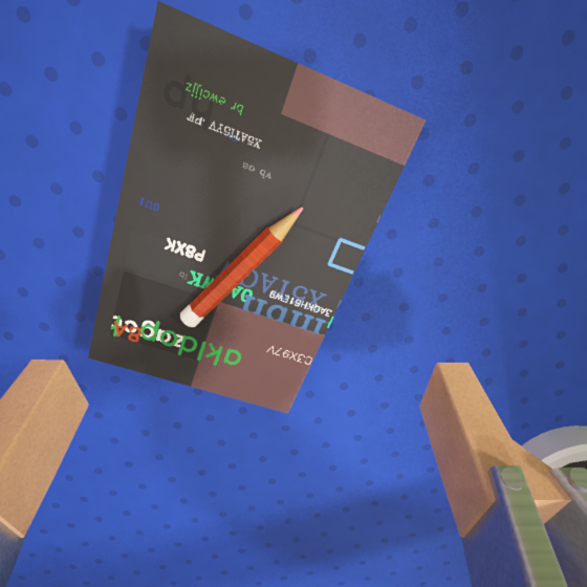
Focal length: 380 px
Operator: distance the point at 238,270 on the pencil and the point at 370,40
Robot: approx. 125 mm
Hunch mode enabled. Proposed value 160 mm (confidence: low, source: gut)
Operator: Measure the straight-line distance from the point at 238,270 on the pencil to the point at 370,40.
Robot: approx. 125 mm
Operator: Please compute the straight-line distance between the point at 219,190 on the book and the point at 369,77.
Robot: approx. 91 mm
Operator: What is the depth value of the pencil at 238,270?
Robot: approx. 186 mm
